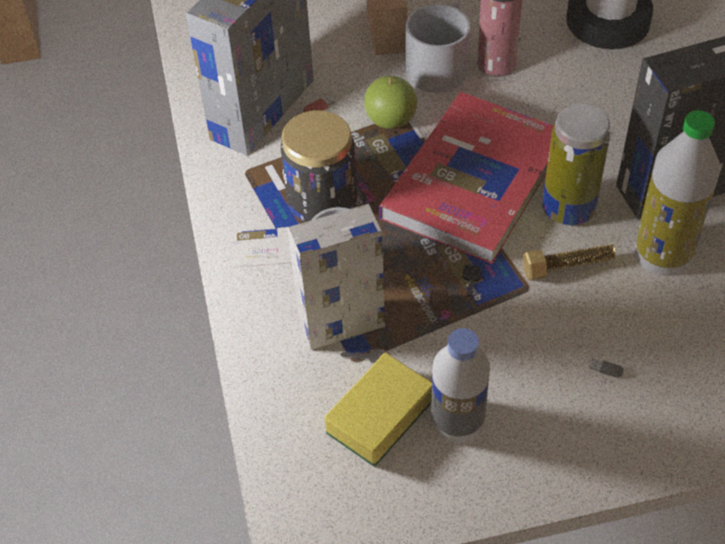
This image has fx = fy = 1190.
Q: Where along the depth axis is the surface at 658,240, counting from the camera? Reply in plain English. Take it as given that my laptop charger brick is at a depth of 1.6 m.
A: The camera sees the surface at 658,240 at a depth of 1.4 m.
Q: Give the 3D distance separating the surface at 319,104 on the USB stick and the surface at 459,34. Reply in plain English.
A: The 3D distance between the surface at 319,104 on the USB stick and the surface at 459,34 comes to 0.2 m.
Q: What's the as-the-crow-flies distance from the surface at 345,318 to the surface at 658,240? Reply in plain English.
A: Measured point to point, the surface at 345,318 and the surface at 658,240 are 0.4 m apart.
